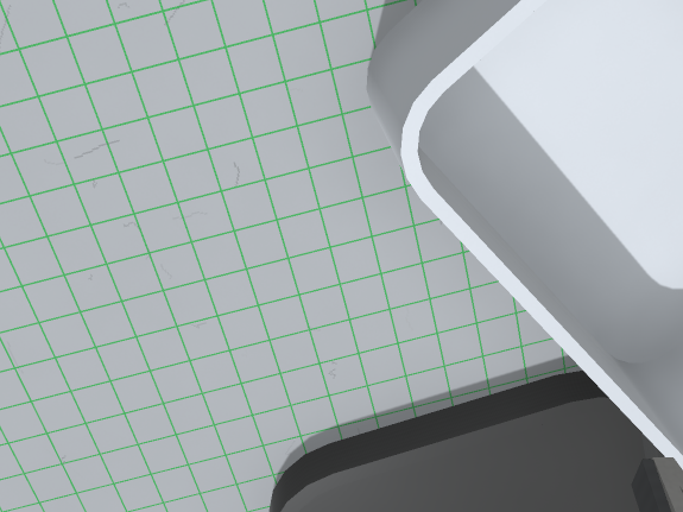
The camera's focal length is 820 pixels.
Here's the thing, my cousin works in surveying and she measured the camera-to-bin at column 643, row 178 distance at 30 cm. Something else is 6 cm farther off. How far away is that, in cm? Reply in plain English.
That would be 36 cm.
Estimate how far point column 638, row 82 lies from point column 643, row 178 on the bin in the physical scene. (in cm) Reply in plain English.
I get 3.6 cm.
